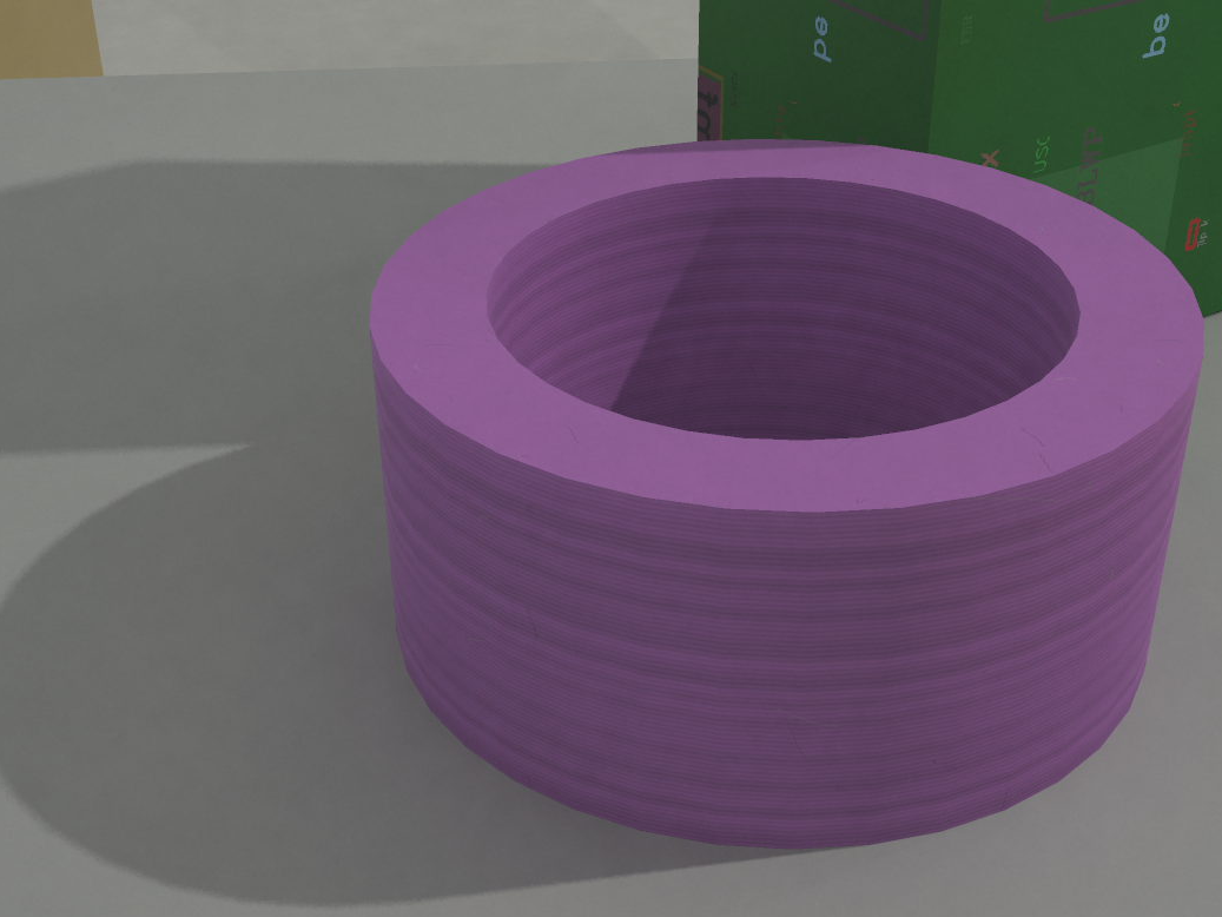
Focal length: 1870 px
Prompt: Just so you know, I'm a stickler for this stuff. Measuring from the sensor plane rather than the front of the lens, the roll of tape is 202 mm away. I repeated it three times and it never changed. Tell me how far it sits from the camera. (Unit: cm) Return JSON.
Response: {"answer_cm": 20.2}

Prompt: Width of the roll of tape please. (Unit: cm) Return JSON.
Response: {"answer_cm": 9.8}

